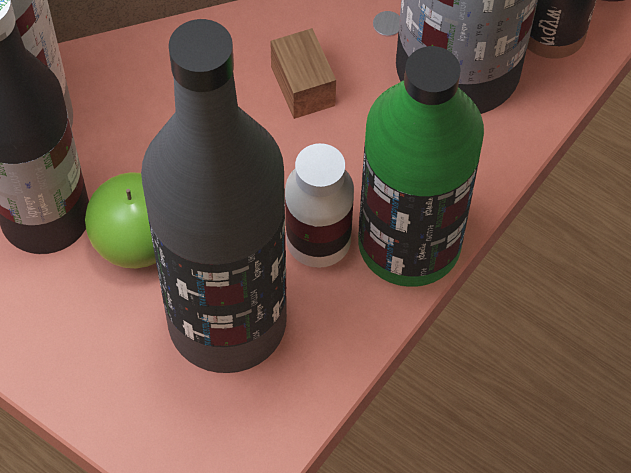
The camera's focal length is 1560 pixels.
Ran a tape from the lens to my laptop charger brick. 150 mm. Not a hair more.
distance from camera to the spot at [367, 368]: 976 mm.
